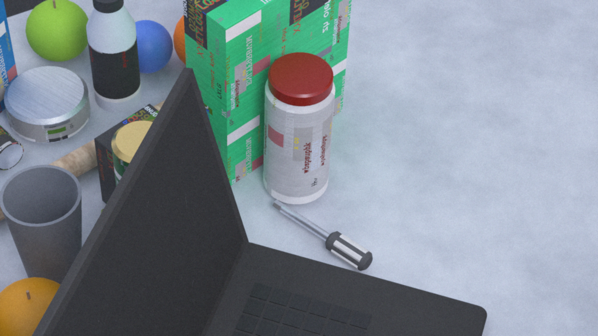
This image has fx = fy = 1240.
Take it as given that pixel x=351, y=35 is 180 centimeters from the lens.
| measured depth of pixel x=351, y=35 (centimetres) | 180 |
